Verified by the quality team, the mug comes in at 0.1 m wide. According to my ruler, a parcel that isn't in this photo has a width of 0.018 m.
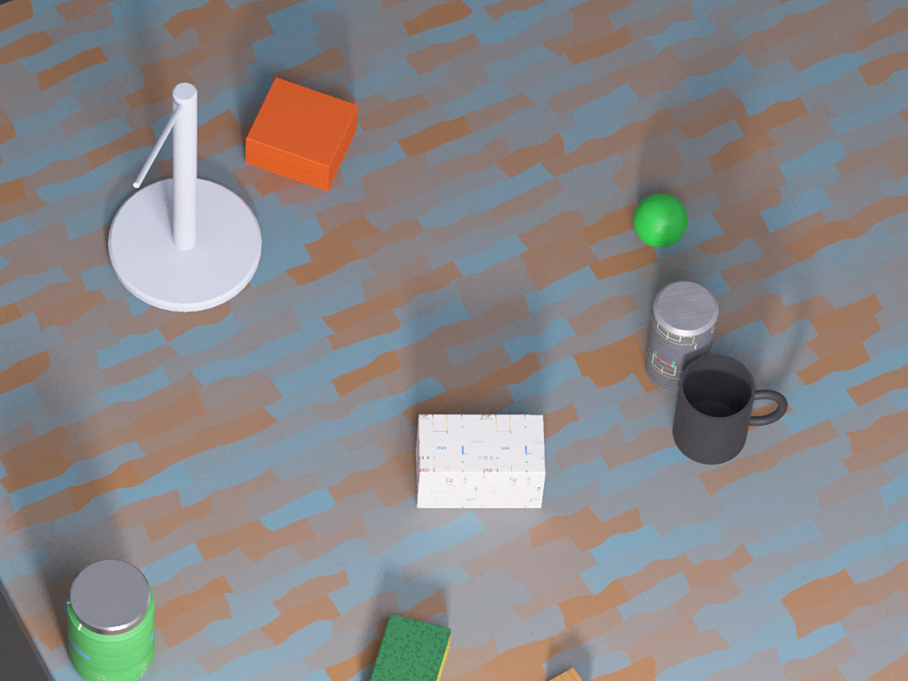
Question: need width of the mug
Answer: 0.1 m

